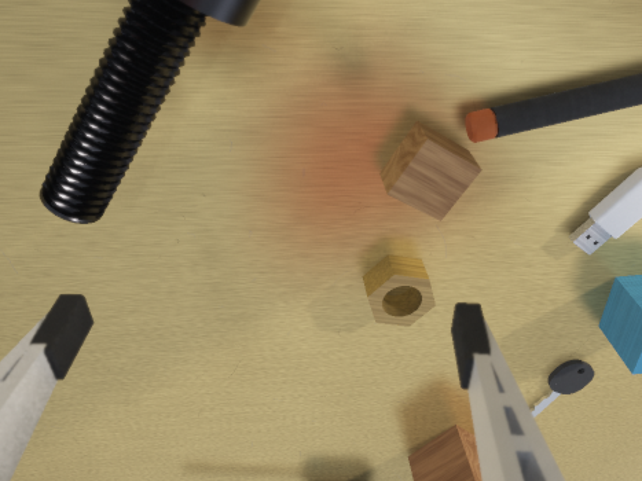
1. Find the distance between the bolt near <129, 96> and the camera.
15.8 centimeters
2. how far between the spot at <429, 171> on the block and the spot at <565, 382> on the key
16 centimeters
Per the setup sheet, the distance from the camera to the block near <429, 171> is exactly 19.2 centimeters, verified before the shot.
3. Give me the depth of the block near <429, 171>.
19.2 centimeters
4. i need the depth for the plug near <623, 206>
21.7 centimeters
